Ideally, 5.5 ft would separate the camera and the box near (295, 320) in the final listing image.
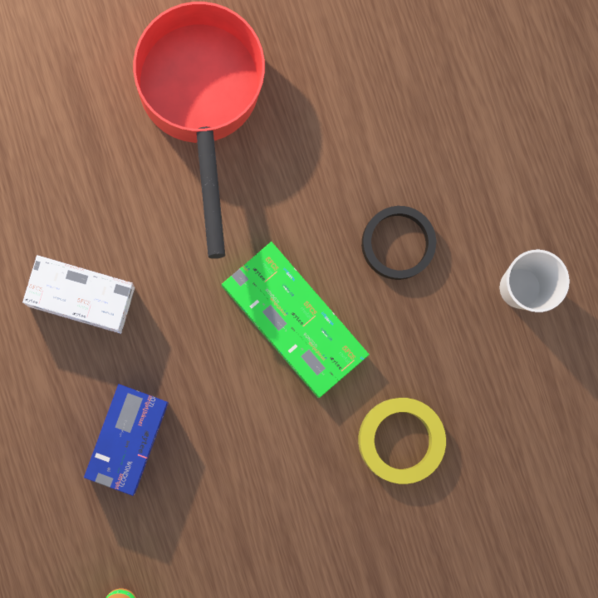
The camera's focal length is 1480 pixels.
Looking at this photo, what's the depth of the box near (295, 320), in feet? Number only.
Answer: 6.4
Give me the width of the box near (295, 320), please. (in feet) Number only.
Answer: 0.3
